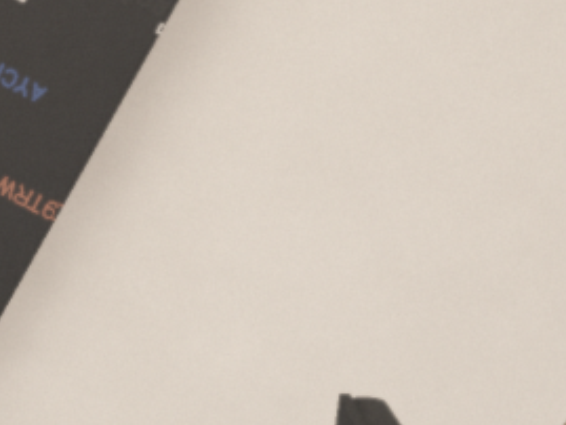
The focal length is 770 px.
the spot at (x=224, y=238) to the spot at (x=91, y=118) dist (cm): 4.2
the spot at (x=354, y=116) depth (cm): 17
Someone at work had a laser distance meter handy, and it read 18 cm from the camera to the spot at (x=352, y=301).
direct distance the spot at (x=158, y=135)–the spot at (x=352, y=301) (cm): 5.9
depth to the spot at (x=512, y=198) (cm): 17.8
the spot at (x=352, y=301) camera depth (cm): 18
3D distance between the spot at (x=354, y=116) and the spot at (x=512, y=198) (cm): 4
